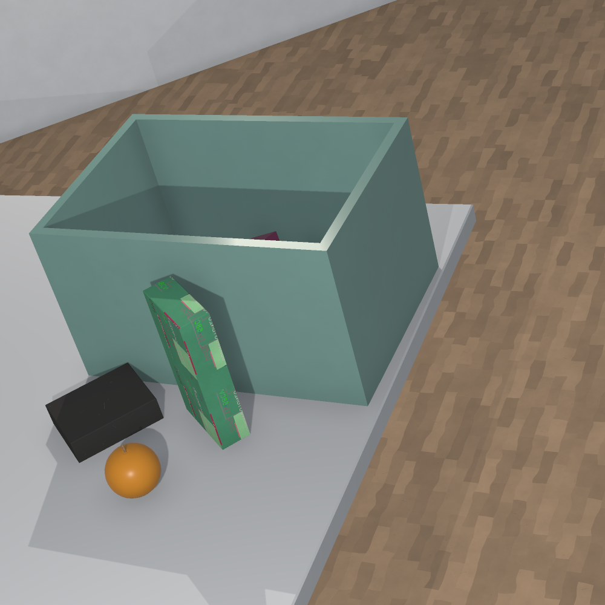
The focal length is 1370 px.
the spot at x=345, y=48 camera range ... 12.9 ft
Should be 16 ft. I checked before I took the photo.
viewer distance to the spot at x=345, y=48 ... 16 ft
